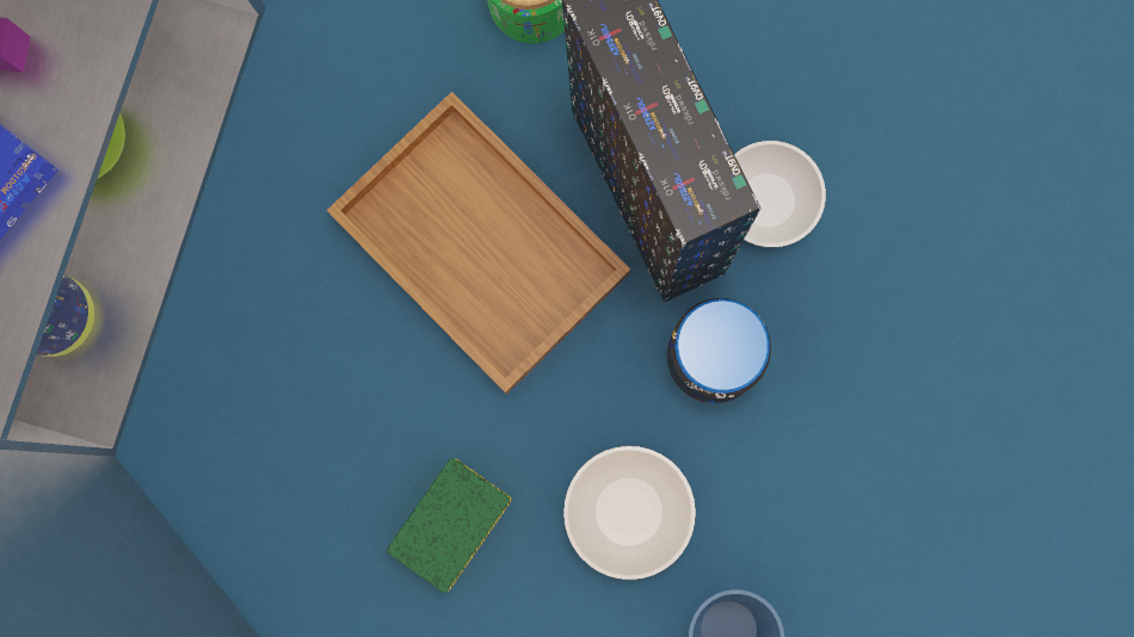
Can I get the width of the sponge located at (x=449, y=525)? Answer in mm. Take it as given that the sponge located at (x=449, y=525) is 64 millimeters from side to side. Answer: 64 millimeters wide.
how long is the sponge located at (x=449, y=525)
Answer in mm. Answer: 98 millimeters.
